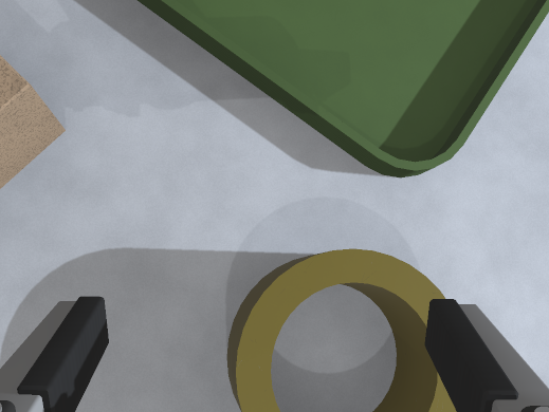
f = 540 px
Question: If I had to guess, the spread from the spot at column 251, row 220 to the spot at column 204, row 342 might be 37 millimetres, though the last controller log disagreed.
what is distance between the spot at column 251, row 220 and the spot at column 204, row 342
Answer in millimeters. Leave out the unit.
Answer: 68

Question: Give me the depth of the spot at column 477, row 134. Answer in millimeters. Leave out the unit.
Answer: 318

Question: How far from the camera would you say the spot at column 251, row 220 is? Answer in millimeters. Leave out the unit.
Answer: 289

